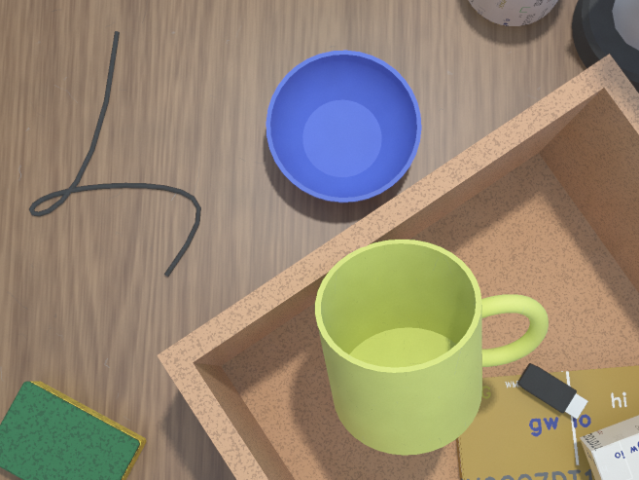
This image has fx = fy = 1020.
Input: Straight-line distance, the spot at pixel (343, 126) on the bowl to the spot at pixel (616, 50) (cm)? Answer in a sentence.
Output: Going straight from the spot at pixel (343, 126) on the bowl to the spot at pixel (616, 50) covers 19.7cm.
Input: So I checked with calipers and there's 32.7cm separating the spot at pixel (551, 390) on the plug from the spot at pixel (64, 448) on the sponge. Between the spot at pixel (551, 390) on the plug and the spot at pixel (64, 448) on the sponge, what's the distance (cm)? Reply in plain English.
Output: Straight-line distance, the spot at pixel (551, 390) on the plug to the spot at pixel (64, 448) on the sponge: 32.7cm.
